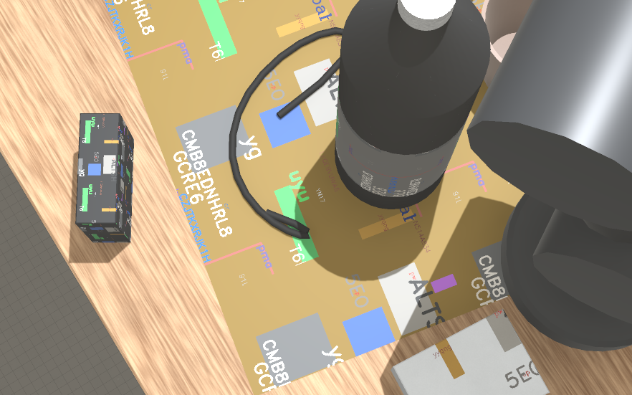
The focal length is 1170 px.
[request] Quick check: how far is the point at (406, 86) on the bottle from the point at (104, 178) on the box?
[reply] Approximately 274 millimetres.
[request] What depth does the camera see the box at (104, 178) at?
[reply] About 840 millimetres.
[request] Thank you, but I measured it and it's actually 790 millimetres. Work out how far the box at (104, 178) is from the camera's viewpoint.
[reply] Based on your figure, 790 millimetres.
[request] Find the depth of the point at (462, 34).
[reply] That's 612 millimetres.
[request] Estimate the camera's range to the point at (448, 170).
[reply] That's 858 millimetres.
